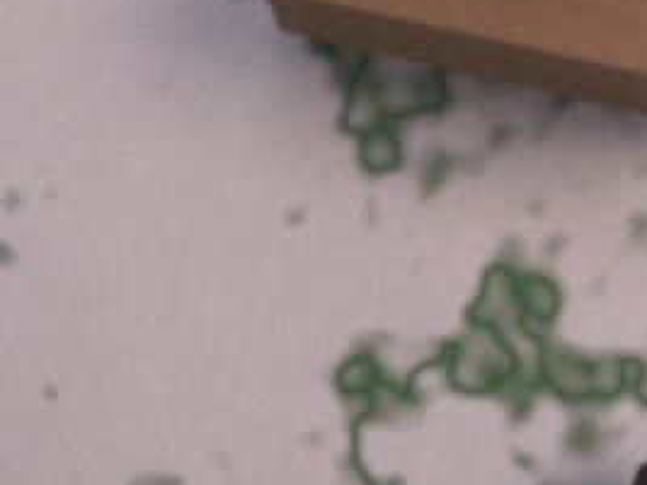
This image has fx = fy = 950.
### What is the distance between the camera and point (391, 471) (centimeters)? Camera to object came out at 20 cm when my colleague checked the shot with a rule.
The stated value is 20 cm.

